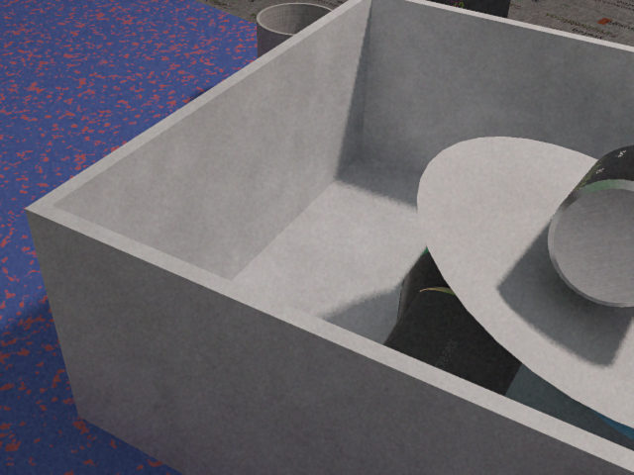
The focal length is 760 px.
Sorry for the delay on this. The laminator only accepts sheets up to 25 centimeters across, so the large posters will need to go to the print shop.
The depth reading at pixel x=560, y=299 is 45.7 centimeters.
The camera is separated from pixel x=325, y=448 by 37.5 centimeters.
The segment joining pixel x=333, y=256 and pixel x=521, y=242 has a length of 19.1 centimeters.
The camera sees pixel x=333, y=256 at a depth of 63.8 centimeters.
